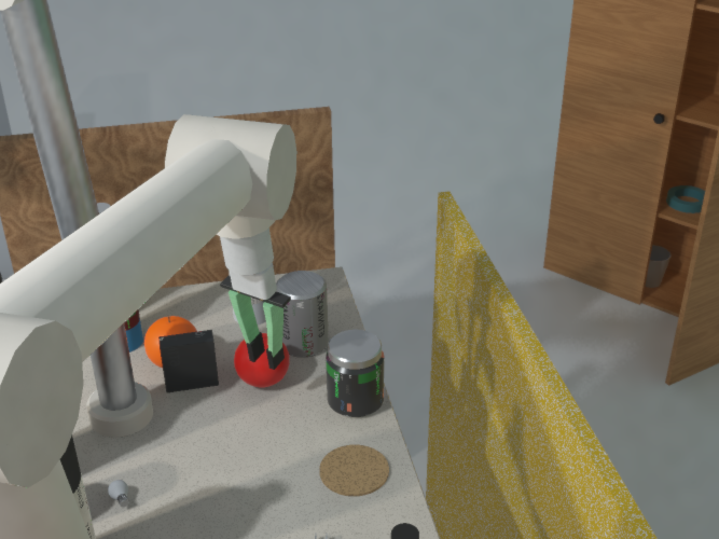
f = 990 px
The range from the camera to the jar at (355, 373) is 51 inches.
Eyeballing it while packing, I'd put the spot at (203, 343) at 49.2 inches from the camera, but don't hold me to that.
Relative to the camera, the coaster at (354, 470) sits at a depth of 49.3 inches.
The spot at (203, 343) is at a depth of 53.4 inches.
